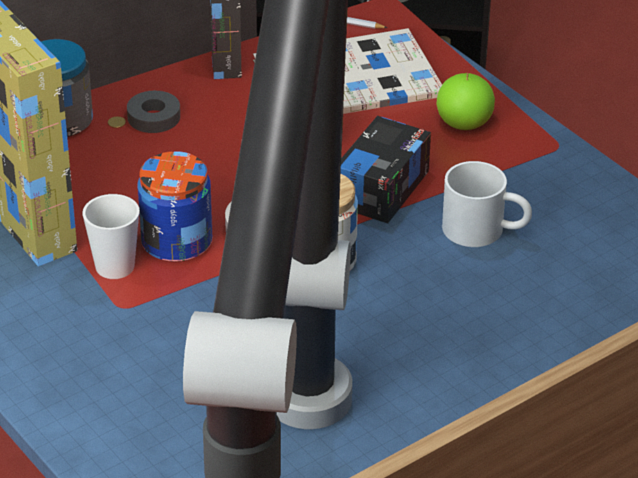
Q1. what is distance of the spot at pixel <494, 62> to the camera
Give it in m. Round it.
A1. about 4.3m

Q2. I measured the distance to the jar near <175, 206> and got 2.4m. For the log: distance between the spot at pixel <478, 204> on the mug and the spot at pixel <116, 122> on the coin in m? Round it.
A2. about 0.5m

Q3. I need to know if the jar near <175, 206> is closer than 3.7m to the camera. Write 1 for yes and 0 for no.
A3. 1

